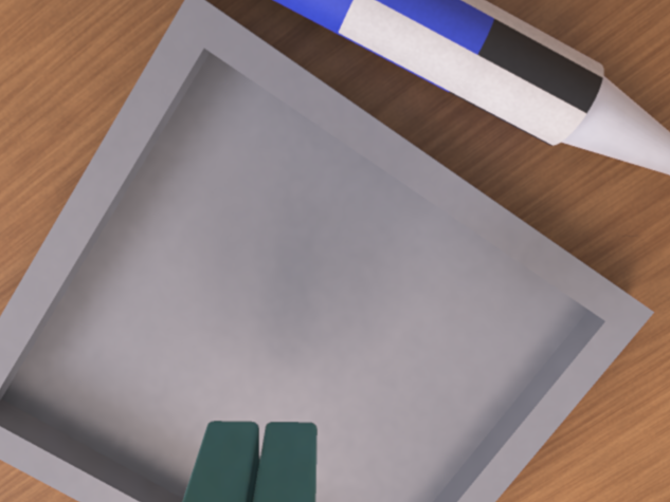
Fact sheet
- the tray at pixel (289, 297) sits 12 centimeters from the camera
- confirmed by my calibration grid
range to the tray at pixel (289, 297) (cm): 12
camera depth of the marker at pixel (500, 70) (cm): 9.9
